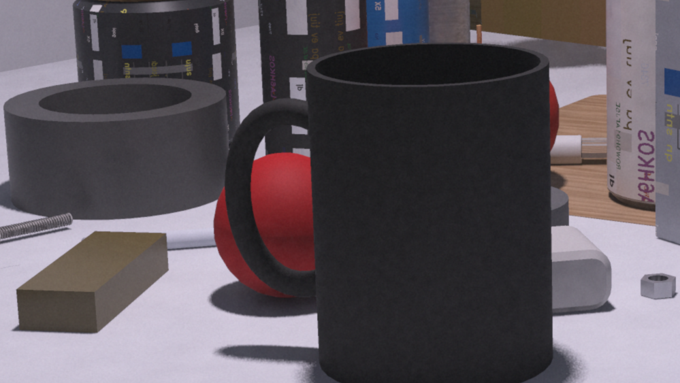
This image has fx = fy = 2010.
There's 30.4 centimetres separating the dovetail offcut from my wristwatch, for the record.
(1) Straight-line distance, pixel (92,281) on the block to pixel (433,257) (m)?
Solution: 0.171
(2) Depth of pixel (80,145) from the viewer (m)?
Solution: 0.956
